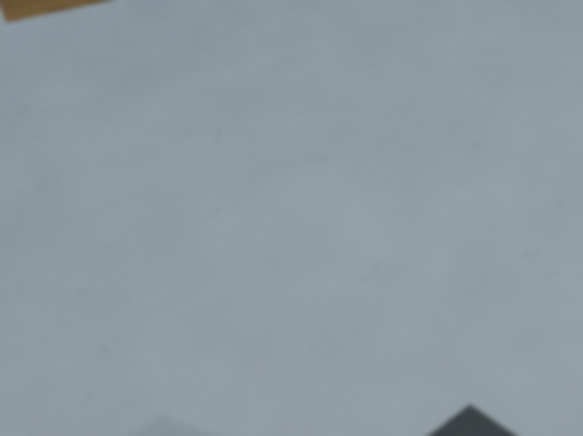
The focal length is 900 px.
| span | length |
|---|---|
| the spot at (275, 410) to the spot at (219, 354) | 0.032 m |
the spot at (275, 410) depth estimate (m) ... 0.245
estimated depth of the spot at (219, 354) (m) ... 0.269
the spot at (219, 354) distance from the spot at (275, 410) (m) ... 0.032
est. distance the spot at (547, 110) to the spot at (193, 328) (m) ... 0.168
